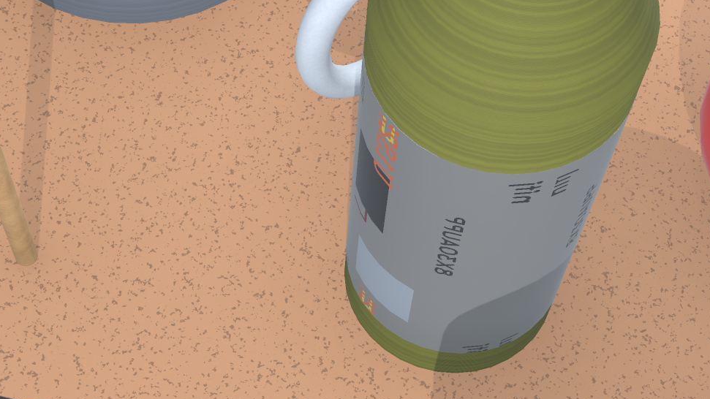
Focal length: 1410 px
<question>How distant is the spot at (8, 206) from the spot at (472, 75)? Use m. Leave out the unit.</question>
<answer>0.157</answer>
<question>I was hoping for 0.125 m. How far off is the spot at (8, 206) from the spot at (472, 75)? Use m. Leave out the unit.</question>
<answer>0.157</answer>
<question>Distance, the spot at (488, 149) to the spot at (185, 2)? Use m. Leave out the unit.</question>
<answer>0.186</answer>
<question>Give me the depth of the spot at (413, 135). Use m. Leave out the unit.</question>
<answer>0.302</answer>
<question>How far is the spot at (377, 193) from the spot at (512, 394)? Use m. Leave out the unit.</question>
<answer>0.093</answer>
